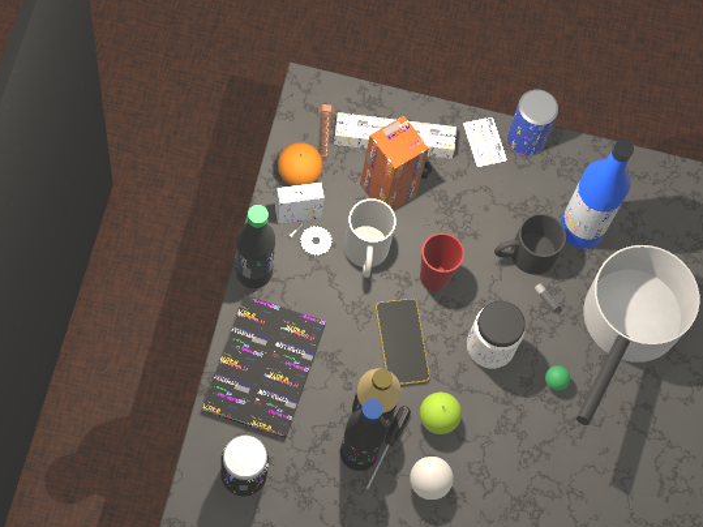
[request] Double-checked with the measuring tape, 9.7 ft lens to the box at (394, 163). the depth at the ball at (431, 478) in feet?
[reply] ~9.5 ft
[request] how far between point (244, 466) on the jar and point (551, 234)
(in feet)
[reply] ~2.5 ft
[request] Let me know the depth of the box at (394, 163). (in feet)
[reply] 9.7 ft
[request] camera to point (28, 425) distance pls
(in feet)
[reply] ~12.1 ft
